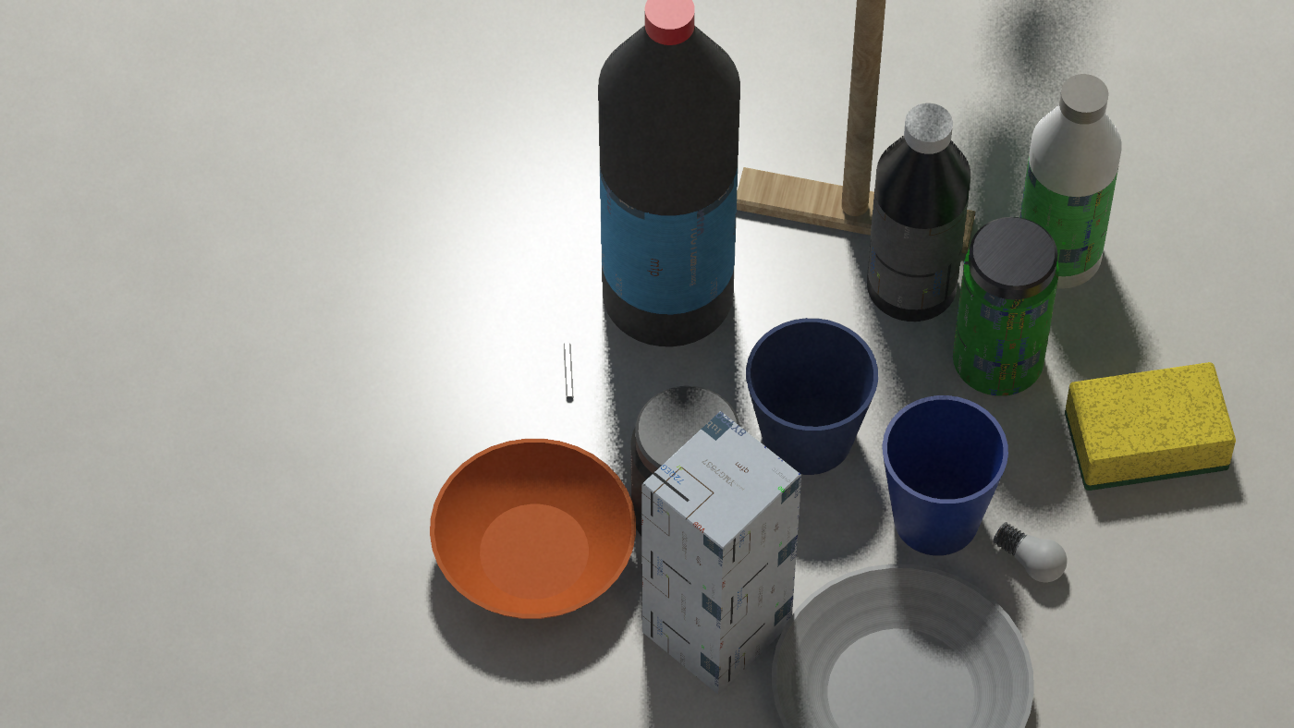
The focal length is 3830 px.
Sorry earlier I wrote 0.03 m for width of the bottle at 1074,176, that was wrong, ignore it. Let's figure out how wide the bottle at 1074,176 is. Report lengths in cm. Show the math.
Distance: about 247.0 cm
Edges: (1026, 173), (1114, 188)
Apparent size = sqrt((1114 - 1026)^2 + (188 - 173)^2) = 89 px
Physical size = distance * apparent size / focal length = 247.0 * 89 / 3830 = 5.7 cm
